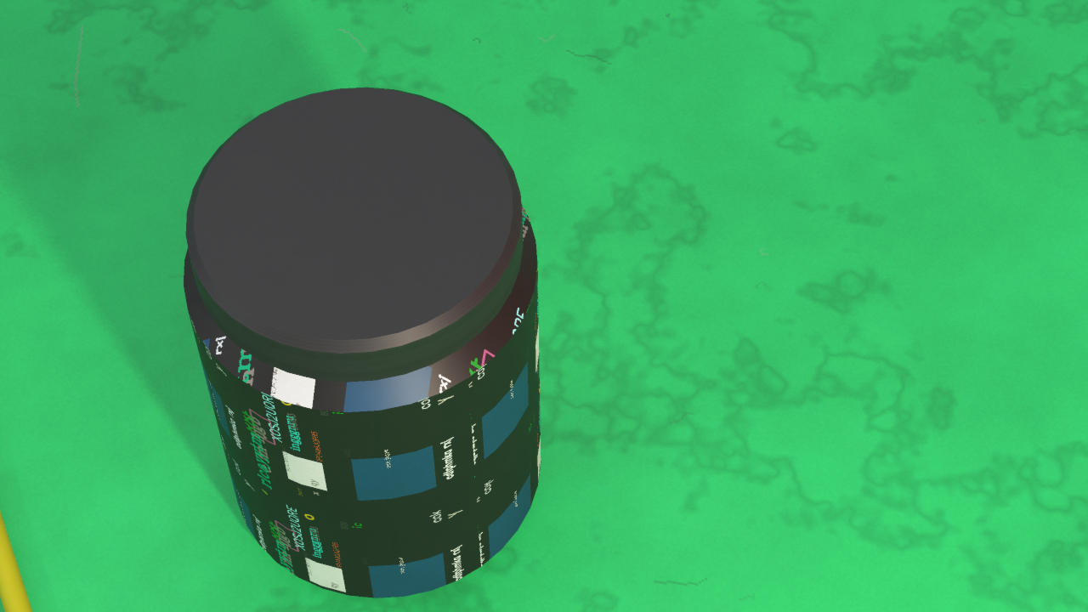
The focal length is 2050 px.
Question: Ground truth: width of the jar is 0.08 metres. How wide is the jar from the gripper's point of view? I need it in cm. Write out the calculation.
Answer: Actual size = 8.0 cm (given)
So the width is 8.0 cm.
